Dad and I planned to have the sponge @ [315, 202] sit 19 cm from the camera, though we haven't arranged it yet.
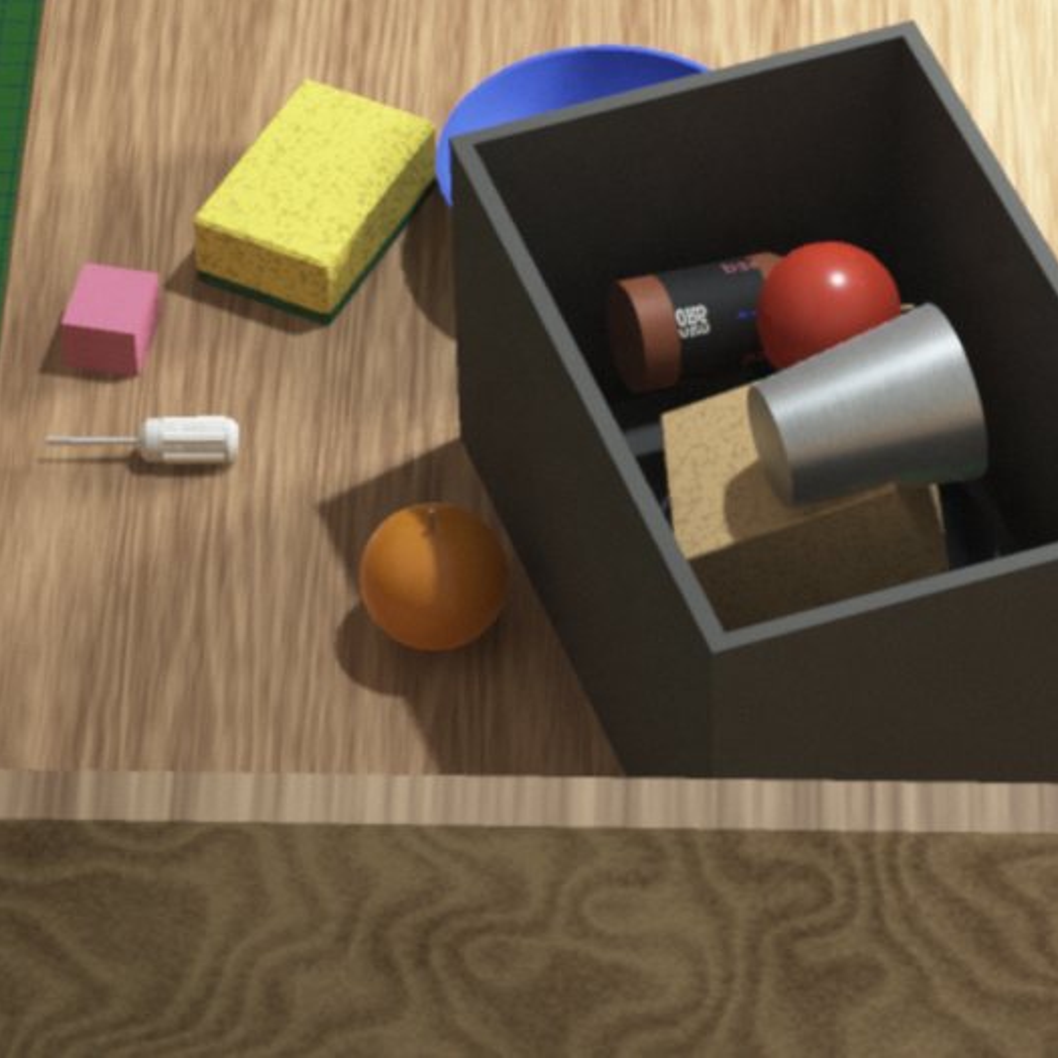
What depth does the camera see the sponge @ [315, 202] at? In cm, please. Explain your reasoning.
Actual size: about 10.7 cm
Edge pixels: (242, 296), (388, 107)
Size in pixels = sqrt((388 - 242)^2 + (296 - 107)^2) = 239 px
Focal length: about 6690 px
Distance from the camera = focal length * actual size / size in pixels = 6690 * 10.7 / 239 = 299.5 cm
